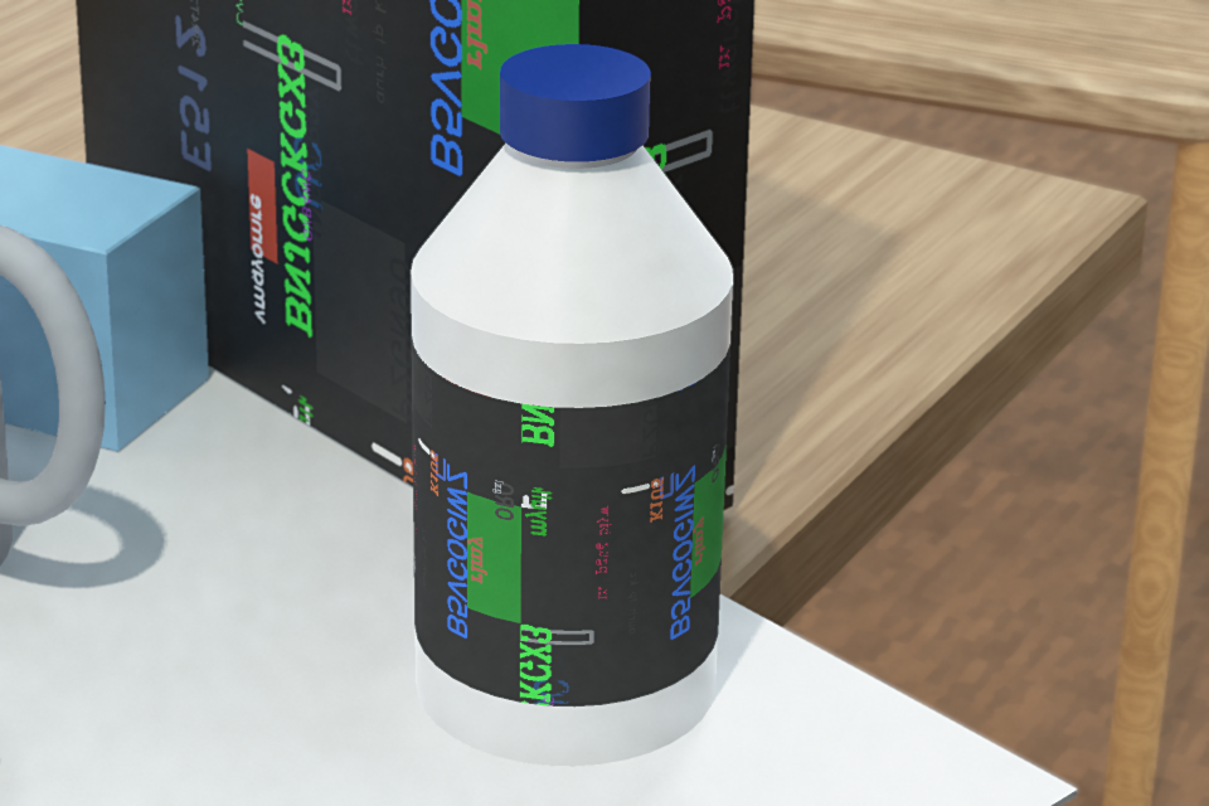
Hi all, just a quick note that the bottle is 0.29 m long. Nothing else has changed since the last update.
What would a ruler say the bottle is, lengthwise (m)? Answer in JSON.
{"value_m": 0.29}
